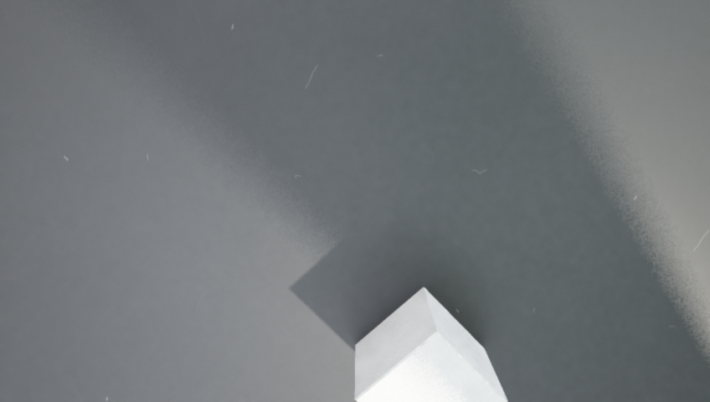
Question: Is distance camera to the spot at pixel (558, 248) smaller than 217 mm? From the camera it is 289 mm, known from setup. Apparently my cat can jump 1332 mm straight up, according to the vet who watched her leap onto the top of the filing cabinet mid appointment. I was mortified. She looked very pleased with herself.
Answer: no

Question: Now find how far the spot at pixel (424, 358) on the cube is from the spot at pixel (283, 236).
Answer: 99 mm

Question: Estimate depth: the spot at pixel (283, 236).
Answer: Depth: 288 mm.

